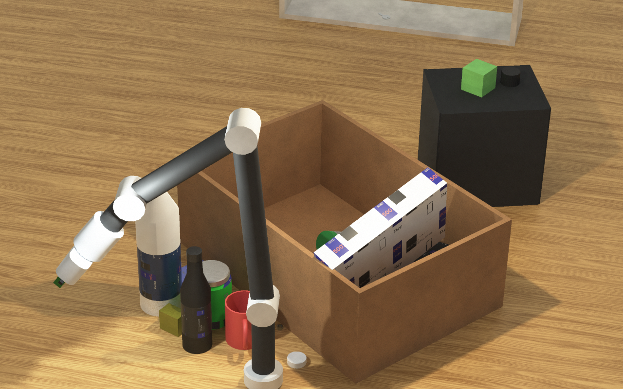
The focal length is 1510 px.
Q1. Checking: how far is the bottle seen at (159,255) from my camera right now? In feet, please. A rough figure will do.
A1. 10

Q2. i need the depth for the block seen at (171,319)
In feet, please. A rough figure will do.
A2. 10

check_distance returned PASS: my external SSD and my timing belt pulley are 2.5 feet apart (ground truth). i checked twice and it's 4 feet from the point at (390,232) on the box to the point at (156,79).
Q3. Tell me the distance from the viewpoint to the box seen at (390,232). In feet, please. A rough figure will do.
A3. 10

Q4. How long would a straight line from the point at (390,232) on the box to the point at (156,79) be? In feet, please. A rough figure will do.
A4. 4

